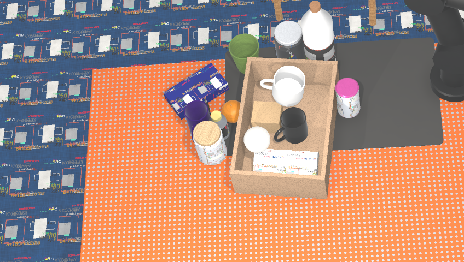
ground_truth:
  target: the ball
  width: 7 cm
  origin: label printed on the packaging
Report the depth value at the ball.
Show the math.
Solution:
Real span ≈ 7.0 cm (as stated)
Edge pixels: (243, 139), (270, 139)
Apparent span = 270 − 243 = 27 px
Focal length ≈ 1130 px
Depth = focal length × real span ÷ apparent span = 1130 × 7.0 ÷ 27 = 293.0 cm
